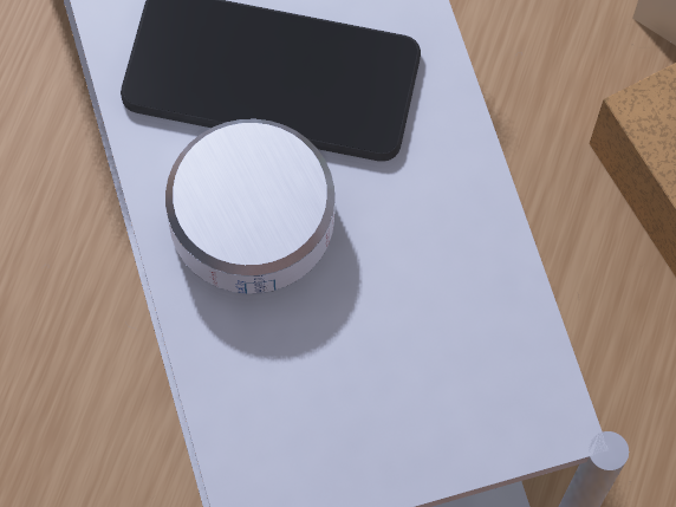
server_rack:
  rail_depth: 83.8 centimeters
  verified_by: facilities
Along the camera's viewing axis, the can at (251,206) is 97.1 centimeters out.
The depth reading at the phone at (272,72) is 102.7 centimeters.
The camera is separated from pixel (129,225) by 128.6 centimeters.
